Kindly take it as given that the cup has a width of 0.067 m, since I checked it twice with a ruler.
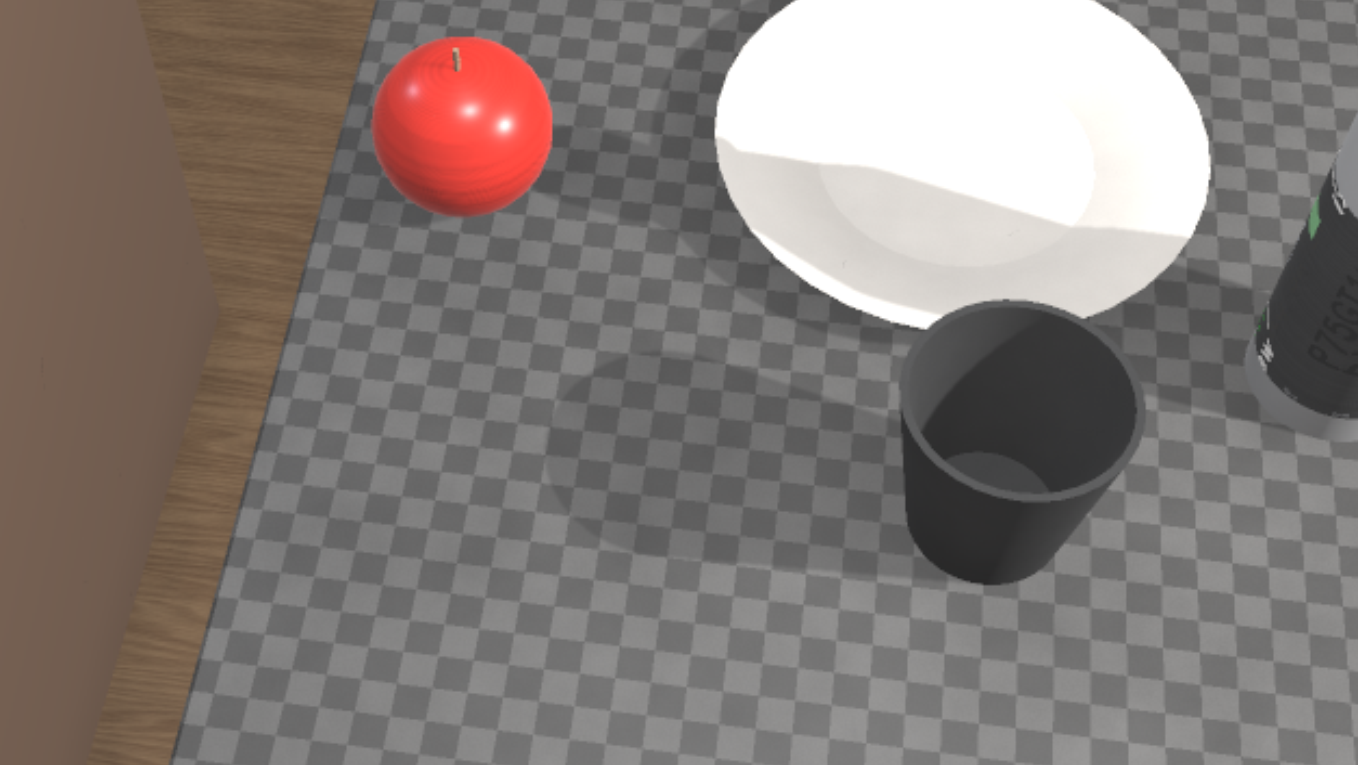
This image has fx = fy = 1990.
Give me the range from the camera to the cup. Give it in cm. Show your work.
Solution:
Real size: about 6.7 cm (your figure)
Edge pixels: (905, 357), (1091, 506)
Size in the image = sqrt((1091 - 905)^2 + (506 - 357)^2) = 238 px
Depth = focal length * real size / size in the image = 1990 * 6.7 / 238 = 56.0 cm
